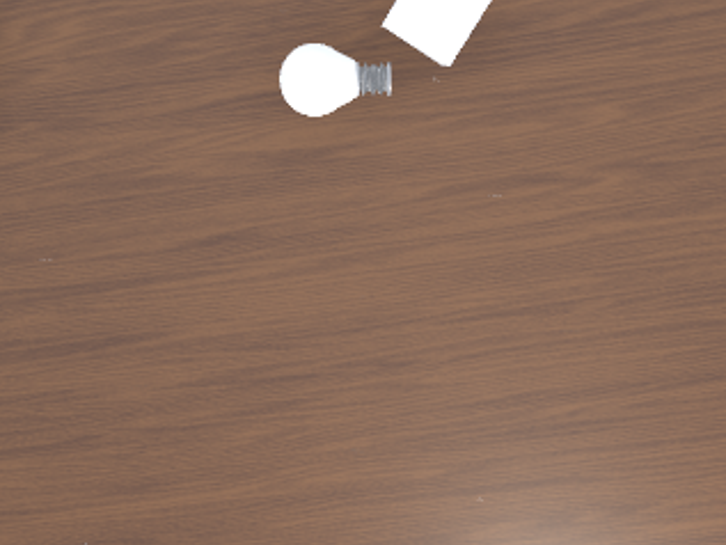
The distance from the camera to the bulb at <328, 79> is 36.5 centimetres.
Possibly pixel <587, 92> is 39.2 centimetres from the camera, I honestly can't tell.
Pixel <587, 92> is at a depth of 39.9 centimetres.
